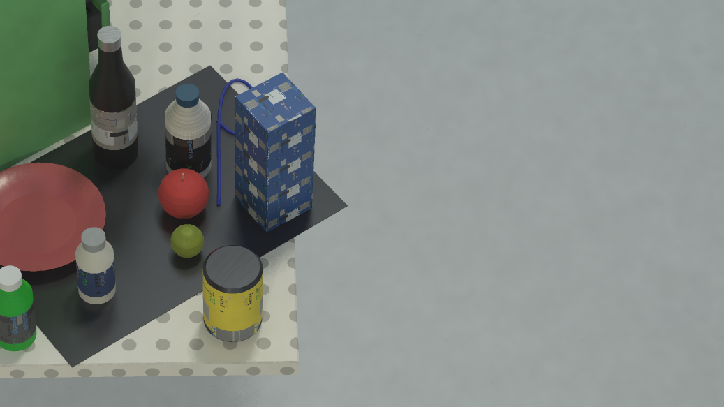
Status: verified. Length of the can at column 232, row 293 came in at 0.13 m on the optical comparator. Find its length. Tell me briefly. 0.13 m.
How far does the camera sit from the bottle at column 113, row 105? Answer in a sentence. It's 3.2 m away.
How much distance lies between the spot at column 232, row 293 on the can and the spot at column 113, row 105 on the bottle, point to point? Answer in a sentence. It comes to 0.33 m.
